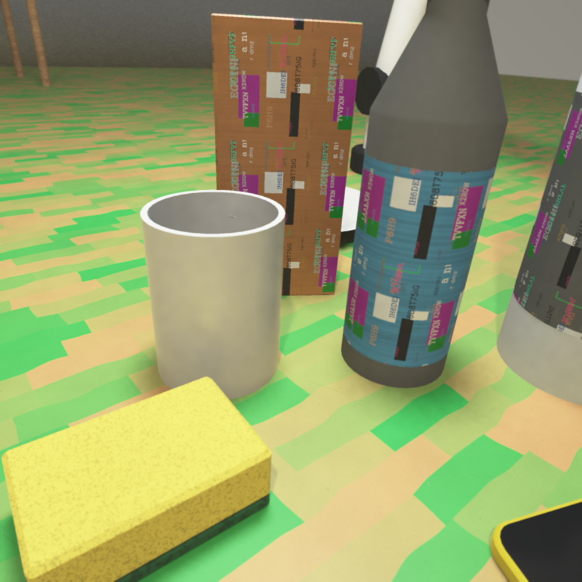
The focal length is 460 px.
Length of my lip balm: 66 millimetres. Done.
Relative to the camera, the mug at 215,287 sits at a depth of 212 millimetres.
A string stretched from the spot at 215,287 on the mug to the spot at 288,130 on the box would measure 132 millimetres.
